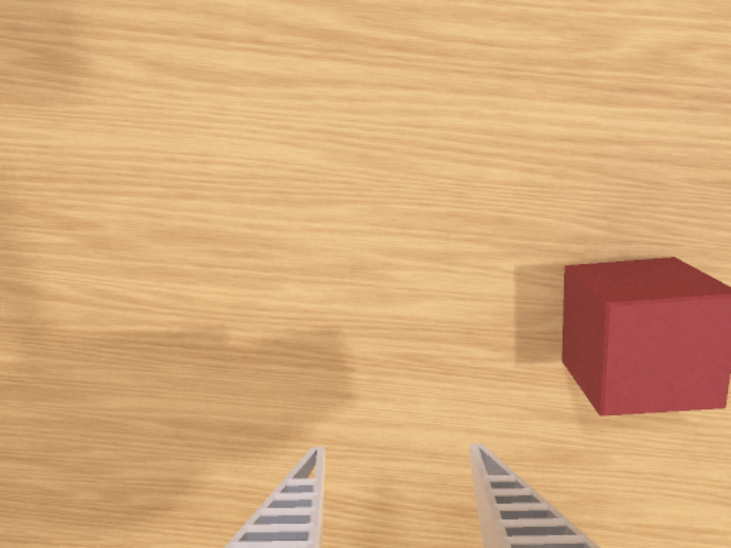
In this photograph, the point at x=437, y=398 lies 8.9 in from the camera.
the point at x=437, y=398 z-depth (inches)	8.9
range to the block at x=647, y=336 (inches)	6.7
